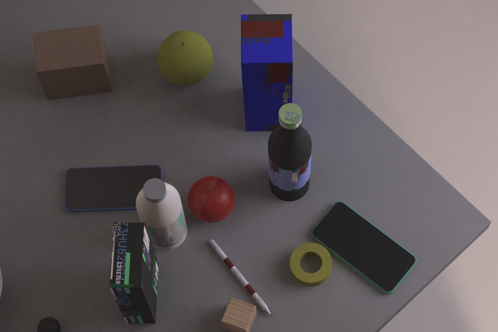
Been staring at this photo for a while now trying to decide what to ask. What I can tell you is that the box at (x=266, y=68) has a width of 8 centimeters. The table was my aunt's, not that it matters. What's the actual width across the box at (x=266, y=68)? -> 8 centimeters
